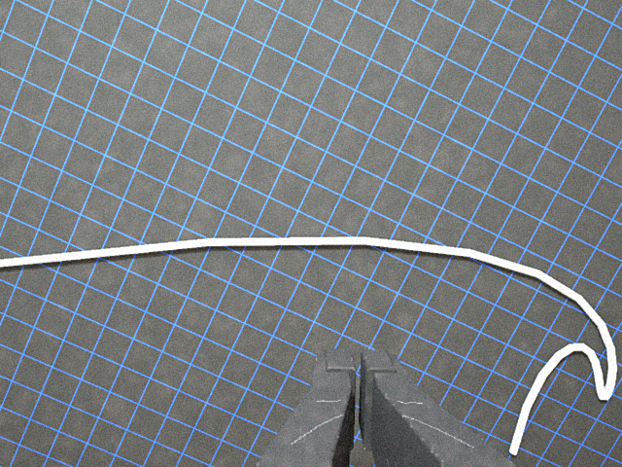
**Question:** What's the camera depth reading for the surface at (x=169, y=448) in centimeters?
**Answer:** Around 20.6 cm.

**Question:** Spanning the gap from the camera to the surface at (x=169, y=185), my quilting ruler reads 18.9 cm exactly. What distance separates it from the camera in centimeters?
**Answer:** 18.9 cm.

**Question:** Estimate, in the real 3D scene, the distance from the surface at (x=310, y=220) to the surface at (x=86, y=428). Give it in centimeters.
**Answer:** Around 14.5 cm.

